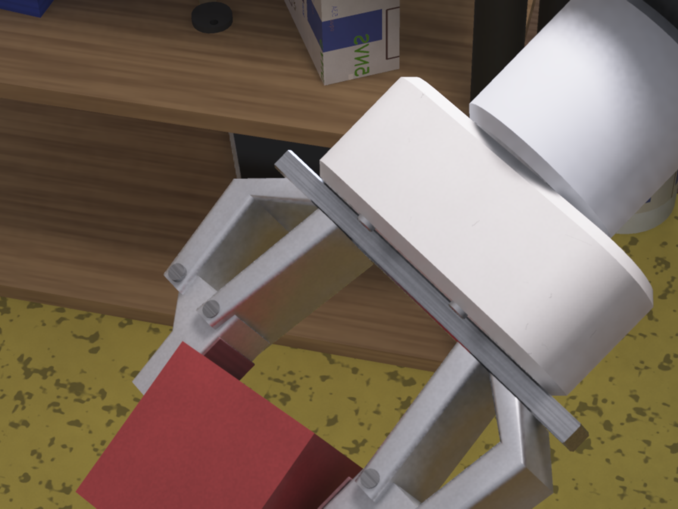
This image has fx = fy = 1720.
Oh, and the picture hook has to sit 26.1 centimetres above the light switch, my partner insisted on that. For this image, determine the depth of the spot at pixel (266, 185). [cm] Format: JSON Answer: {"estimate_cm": 42.7}
